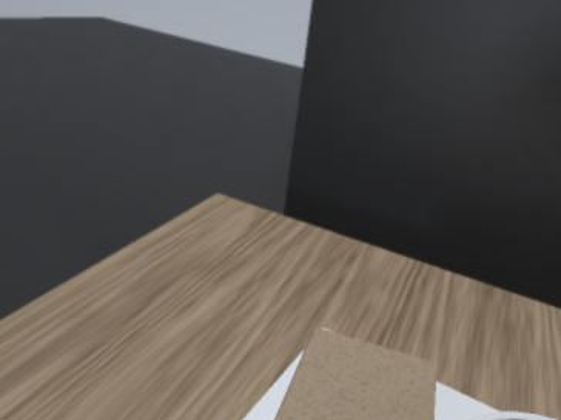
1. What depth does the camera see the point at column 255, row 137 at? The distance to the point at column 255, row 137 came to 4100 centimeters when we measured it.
About 265.2 centimeters, going by the photo. Is 4100 centimeters a typo?
